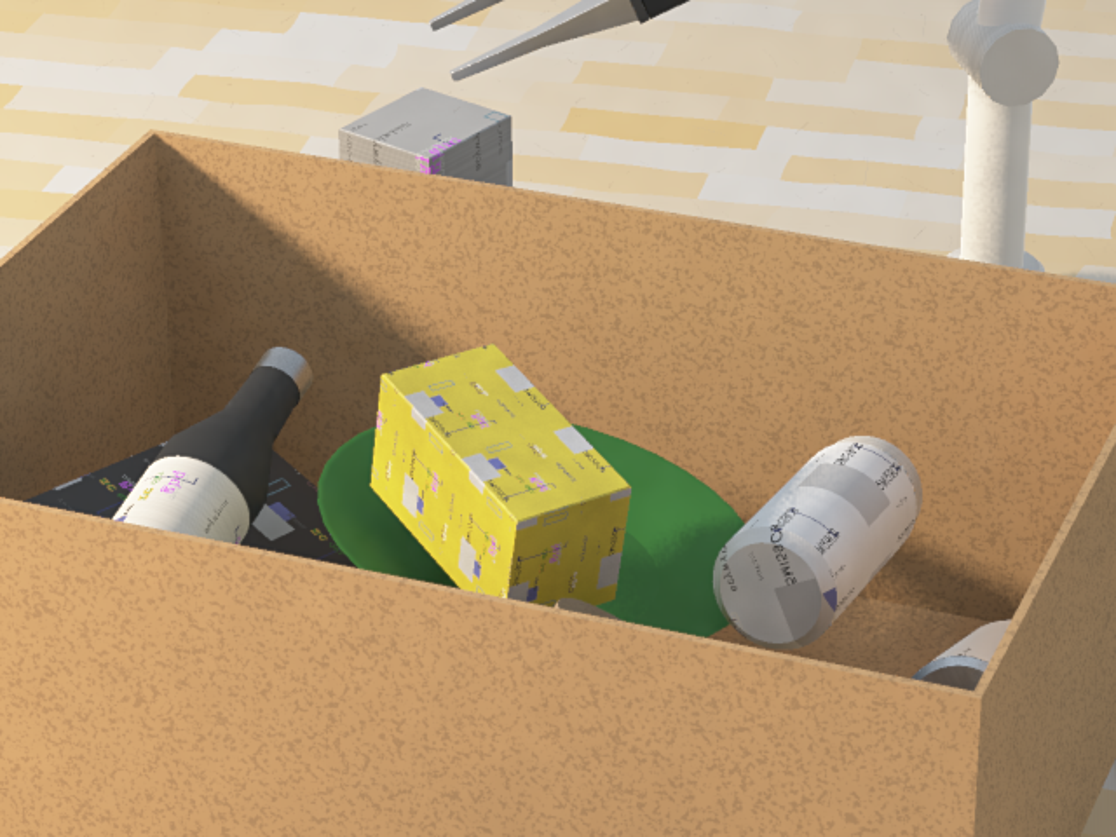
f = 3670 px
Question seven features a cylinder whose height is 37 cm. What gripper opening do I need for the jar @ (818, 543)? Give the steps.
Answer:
Depth ~ 183.5 cm
Opposite edges: (774, 496), (864, 586)
Size in the image = sqrt((864 - 774)**2 + (586 - 496)**2) = 127 px
Physical size = depth * size in the image / focal length = 183.5 * 127 / 3670 = 6.3 cm
